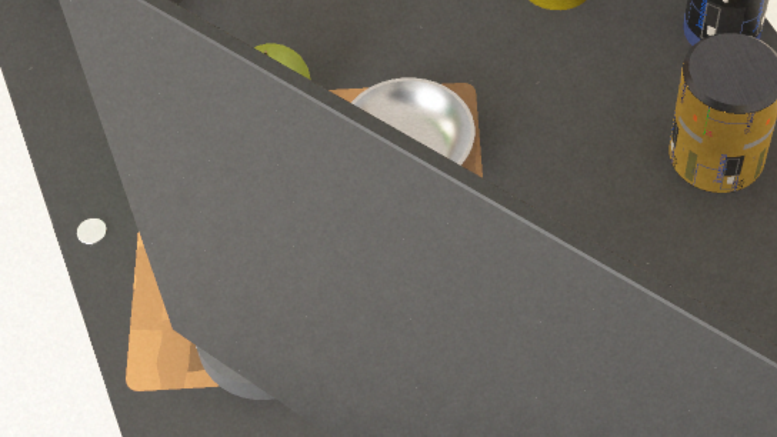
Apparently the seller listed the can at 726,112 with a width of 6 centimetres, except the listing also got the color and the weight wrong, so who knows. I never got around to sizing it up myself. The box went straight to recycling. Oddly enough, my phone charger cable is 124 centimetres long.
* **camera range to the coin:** 113 centimetres
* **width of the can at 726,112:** 7 centimetres
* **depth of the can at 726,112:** 106 centimetres
